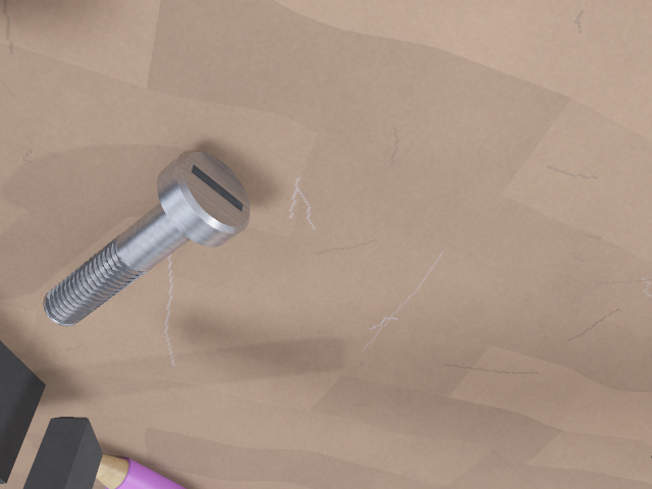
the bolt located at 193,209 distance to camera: 3.6 inches
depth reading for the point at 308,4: 3.4 inches
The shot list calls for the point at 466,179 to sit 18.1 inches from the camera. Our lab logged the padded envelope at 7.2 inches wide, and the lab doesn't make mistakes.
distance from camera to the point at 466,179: 4.2 inches
